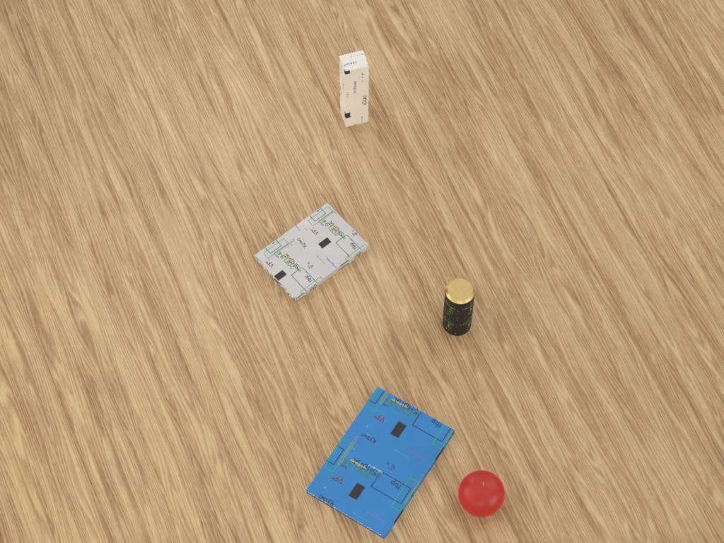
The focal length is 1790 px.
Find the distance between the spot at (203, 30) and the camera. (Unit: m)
3.64
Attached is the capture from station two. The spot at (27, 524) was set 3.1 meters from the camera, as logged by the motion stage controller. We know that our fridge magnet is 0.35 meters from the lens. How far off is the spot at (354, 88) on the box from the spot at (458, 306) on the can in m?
0.5
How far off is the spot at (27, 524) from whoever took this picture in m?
3.1
